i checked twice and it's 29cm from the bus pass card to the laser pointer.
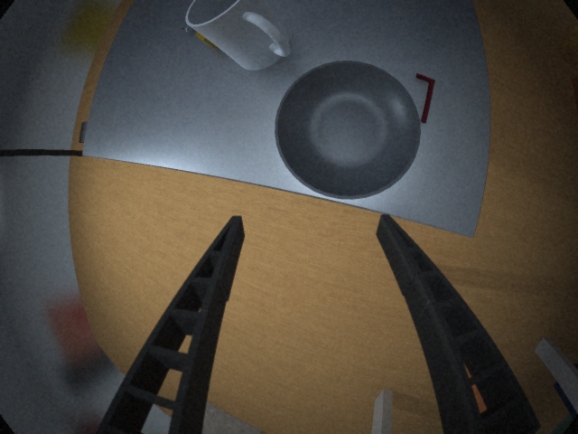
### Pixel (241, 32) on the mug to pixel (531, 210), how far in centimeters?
141.5cm.

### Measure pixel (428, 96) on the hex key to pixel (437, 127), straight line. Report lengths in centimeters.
3.2cm.

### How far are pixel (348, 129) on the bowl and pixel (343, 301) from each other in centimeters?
102.4cm.

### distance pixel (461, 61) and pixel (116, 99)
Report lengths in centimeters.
63cm.

